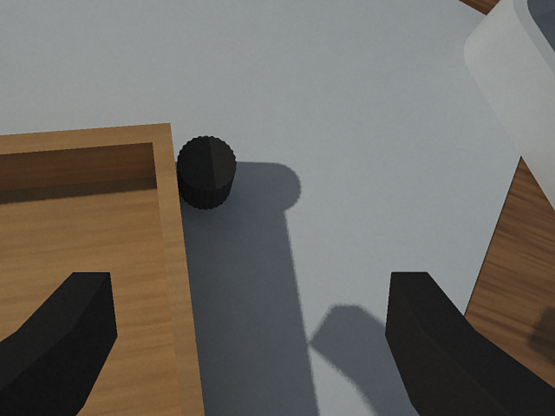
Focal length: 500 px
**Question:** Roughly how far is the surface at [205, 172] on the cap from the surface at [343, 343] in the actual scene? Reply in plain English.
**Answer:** The 3D distance between the surface at [205, 172] on the cap and the surface at [343, 343] comes to 9 centimeters.

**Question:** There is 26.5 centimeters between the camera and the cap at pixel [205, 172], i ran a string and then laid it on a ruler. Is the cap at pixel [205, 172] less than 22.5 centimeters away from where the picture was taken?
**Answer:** No

